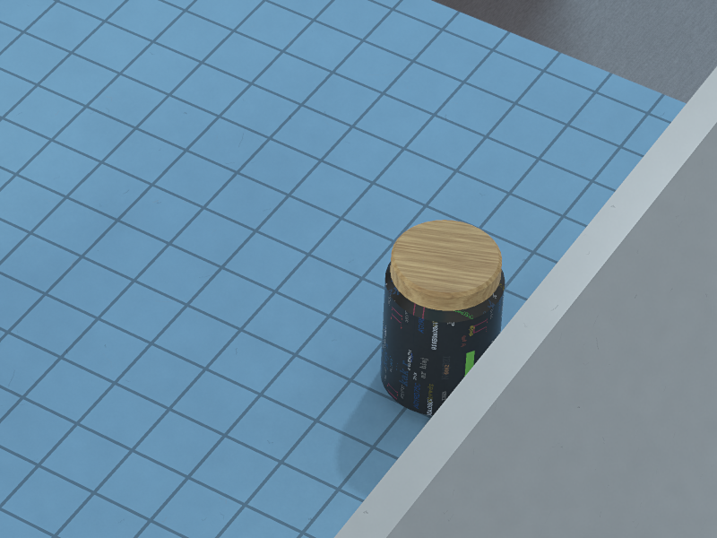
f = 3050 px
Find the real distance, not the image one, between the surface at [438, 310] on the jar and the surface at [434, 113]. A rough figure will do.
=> roughly 0.3 m
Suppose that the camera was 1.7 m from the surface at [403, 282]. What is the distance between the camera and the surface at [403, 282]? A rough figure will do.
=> It's 1.7 m.
